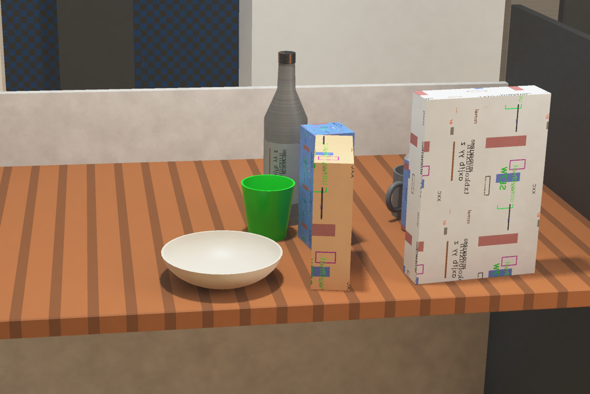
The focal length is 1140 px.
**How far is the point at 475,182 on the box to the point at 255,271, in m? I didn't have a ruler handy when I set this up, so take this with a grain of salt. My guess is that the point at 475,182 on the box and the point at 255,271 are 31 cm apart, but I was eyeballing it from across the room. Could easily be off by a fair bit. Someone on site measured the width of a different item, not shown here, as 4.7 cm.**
0.36 m.

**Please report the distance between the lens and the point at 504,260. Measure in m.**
1.8 m.

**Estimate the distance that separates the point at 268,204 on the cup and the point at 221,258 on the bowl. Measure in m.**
0.13 m.

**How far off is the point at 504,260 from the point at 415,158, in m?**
0.23 m.

